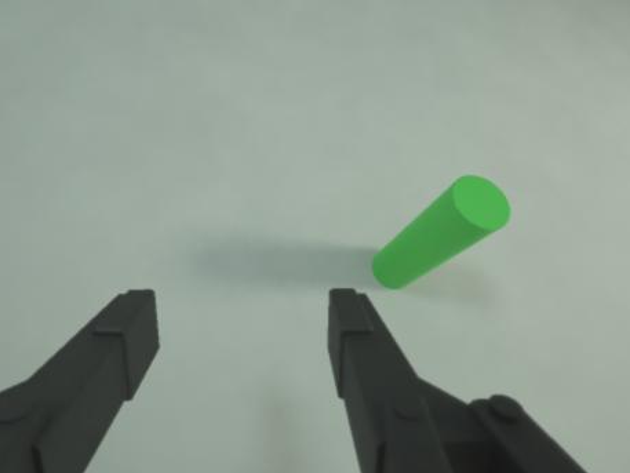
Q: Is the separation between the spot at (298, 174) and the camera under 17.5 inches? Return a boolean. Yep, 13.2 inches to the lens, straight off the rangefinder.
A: true
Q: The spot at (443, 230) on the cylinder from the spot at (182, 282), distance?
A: 7.4 inches
